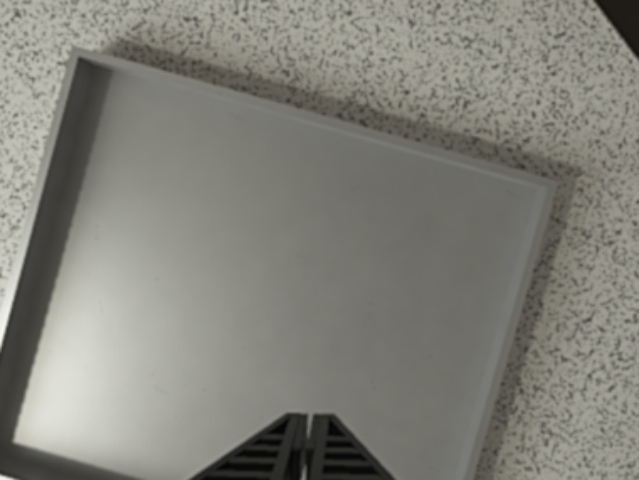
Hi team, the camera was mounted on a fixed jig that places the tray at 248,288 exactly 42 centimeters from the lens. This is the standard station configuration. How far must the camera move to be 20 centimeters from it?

22 centimeters

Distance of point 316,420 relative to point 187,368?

26.4 centimeters

